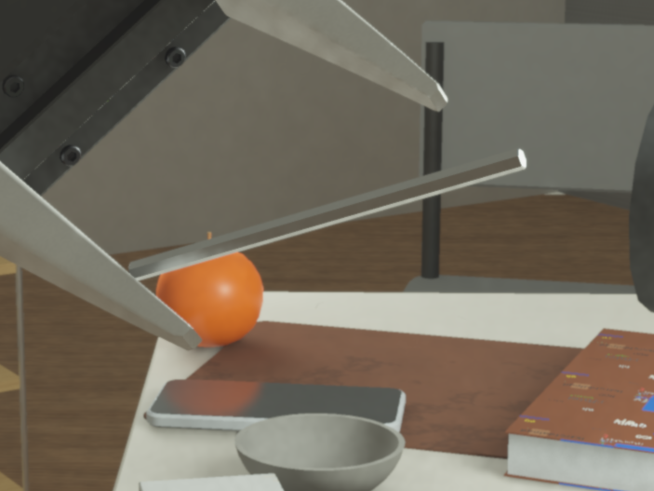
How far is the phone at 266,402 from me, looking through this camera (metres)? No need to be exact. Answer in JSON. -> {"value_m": 1.04}
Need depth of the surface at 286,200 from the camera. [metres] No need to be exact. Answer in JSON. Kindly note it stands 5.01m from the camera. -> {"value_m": 5.01}
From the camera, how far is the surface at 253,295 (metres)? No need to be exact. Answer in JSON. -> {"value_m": 1.13}
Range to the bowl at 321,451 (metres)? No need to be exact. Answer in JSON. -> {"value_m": 0.93}
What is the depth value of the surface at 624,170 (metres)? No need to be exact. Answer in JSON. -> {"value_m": 2.61}
